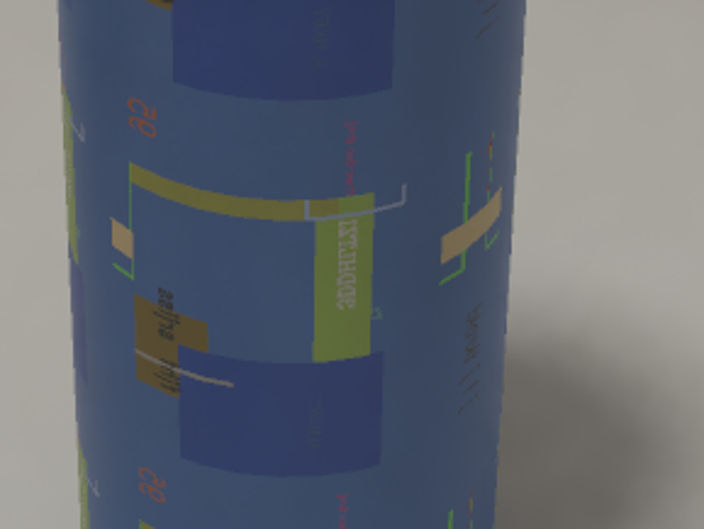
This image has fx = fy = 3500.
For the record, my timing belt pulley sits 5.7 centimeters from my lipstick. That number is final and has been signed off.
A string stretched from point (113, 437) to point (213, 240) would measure 4 centimeters.
